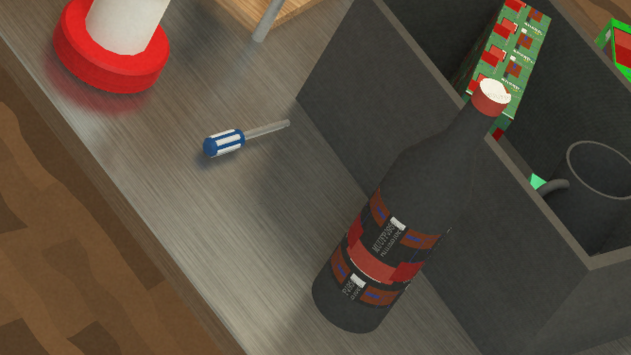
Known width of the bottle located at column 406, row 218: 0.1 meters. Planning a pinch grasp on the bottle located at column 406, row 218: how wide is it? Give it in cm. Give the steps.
True size = 10.0 cm (your figure)
No estimate is needed, so the answer is 10.0 cm.
